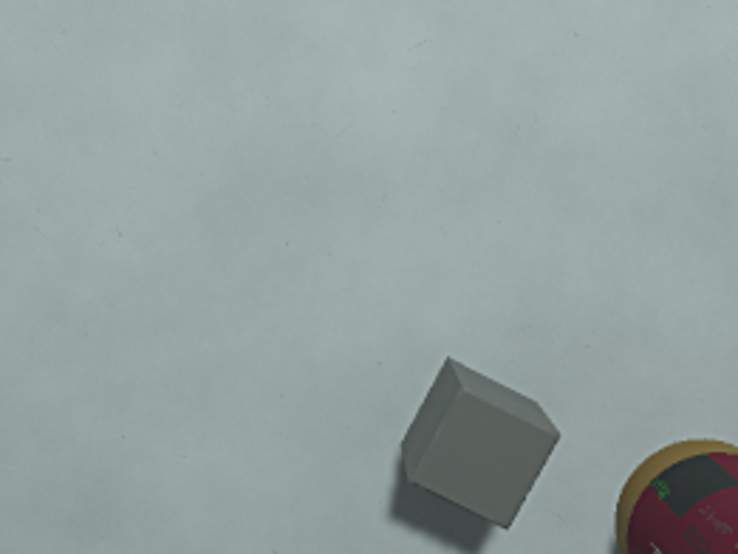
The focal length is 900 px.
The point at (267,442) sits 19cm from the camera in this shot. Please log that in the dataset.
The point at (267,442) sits 19cm from the camera.
